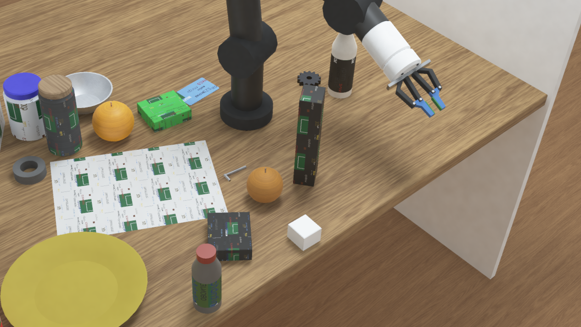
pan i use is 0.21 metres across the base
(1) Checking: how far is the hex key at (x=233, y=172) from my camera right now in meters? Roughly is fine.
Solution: roughly 1.5 metres
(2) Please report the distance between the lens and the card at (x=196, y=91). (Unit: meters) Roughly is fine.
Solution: roughly 1.7 metres
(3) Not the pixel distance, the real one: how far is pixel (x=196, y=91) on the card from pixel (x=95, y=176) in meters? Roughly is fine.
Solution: roughly 0.3 metres
